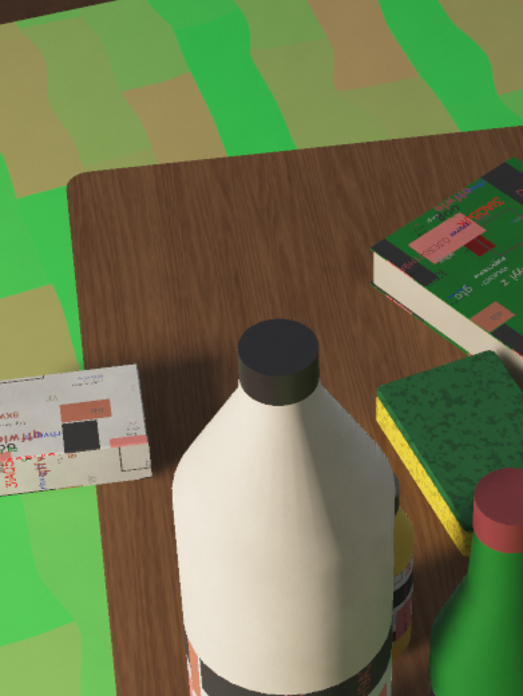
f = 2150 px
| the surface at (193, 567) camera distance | 84.2 cm |
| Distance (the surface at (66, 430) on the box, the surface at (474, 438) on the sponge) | 21.8 cm |
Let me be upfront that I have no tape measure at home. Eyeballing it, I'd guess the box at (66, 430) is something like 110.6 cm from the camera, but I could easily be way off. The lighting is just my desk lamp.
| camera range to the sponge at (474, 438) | 113.9 cm |
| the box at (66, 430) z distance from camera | 115 cm |
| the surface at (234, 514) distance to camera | 81.3 cm |
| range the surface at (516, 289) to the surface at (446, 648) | 36.7 cm |
